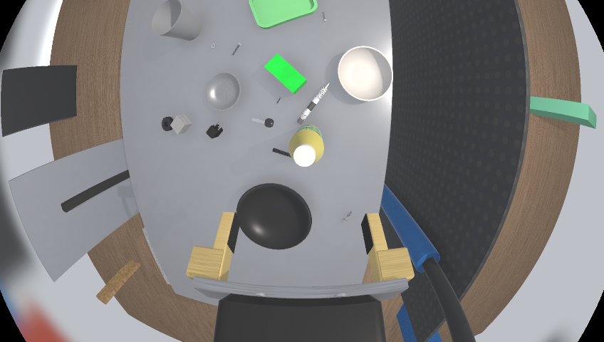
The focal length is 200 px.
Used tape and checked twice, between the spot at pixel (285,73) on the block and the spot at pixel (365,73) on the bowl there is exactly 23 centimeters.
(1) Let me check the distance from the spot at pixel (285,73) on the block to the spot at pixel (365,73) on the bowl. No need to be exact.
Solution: 23 centimeters
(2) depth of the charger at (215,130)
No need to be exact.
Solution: approx. 56 centimeters
